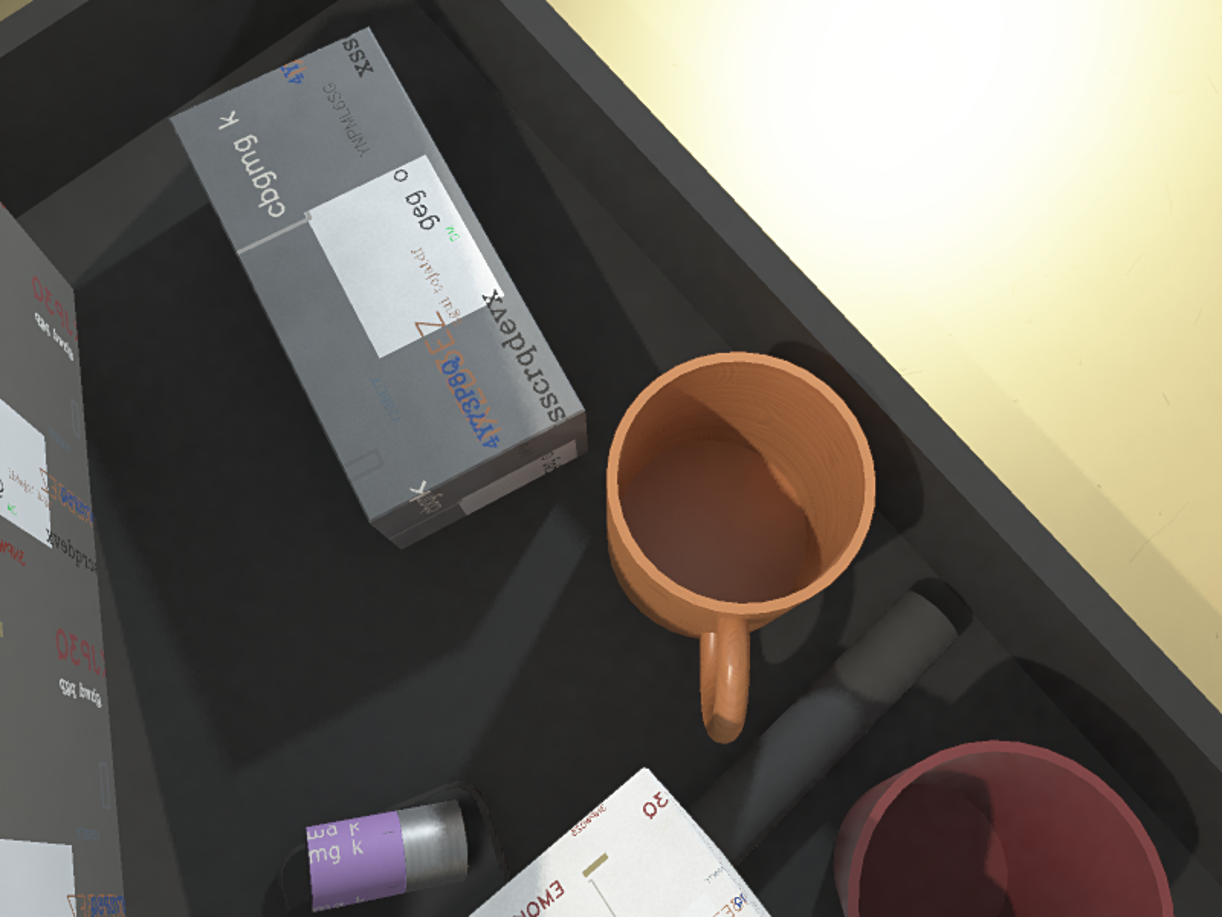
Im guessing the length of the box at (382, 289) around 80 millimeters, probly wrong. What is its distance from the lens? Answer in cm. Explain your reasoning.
True size ≈ 17.9 cm
Edges: (278, 68), (493, 500)
Size in pixels = √((493 − 278)² + (500 − 68)²) = 483 px
Focal length ≈ 1030 px
Depth = focal length × true size ÷ size in pixels = 1030 × 17.9 ÷ 483 = 38.2 cm
